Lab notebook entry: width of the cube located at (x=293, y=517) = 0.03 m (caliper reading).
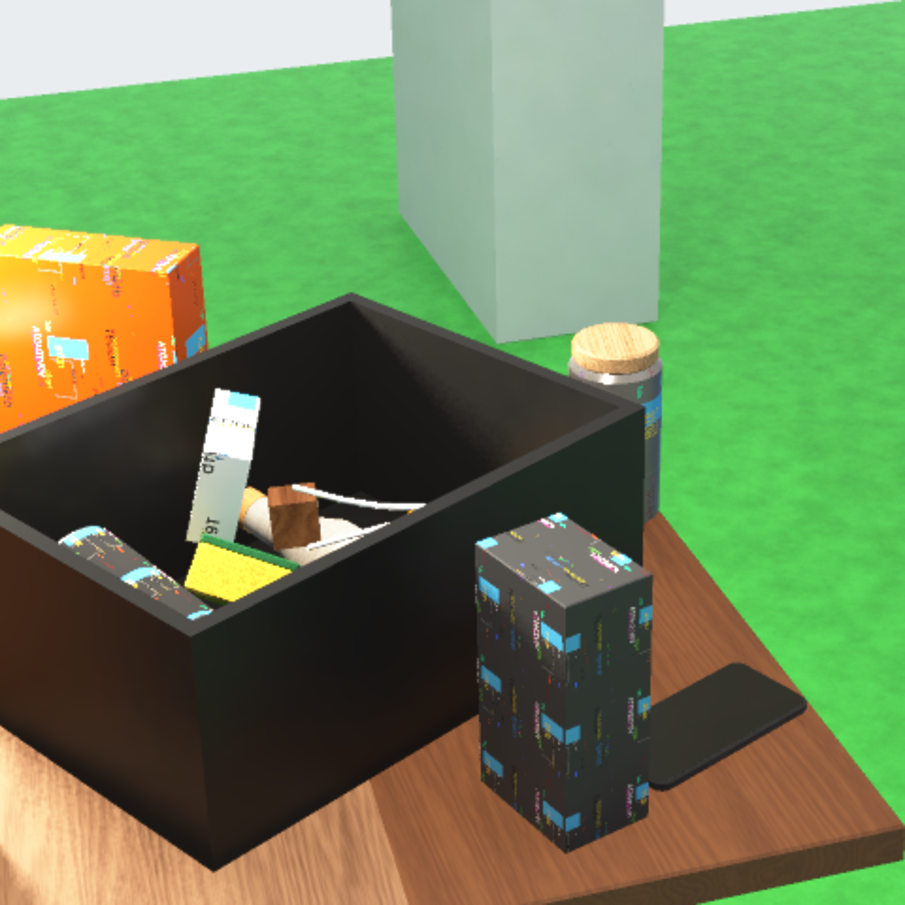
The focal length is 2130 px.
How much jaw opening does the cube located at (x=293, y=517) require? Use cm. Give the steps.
Physical size = 3.0 cm (given)
Answer: 3.0 cm
